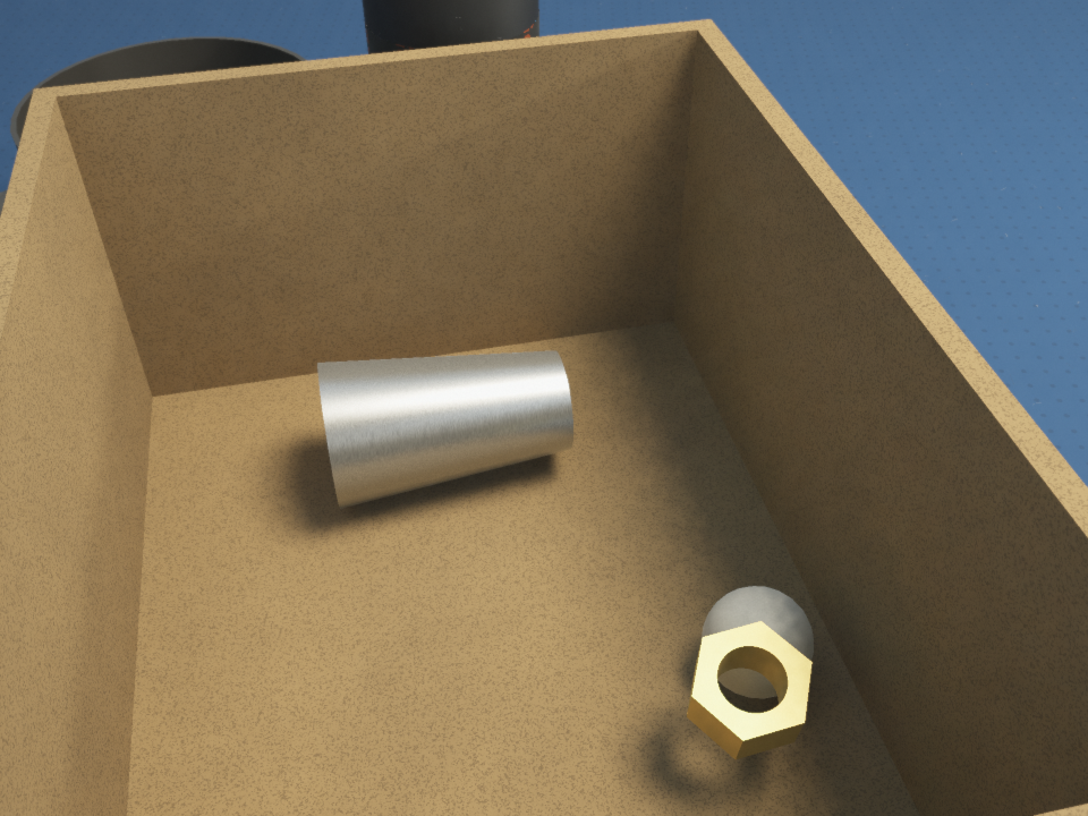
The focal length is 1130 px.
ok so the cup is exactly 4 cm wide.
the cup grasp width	4 cm
